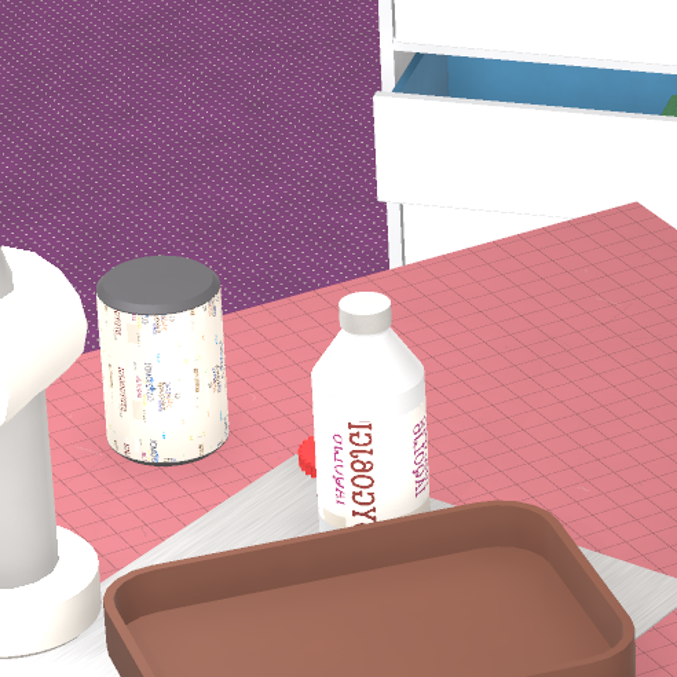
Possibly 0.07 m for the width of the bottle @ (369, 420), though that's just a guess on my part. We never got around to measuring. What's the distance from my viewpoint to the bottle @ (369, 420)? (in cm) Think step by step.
Real size ≈ 6.4 cm
Opposite edges: (314, 413), (425, 408)
Size in the image = √((425 - 314)² + (413 - 408)²) = 111 px
Focal length ≈ 4950 px
Depth = focal length × real size / size in the image = 4950 × 6.4 / 111 = 285.4 cm
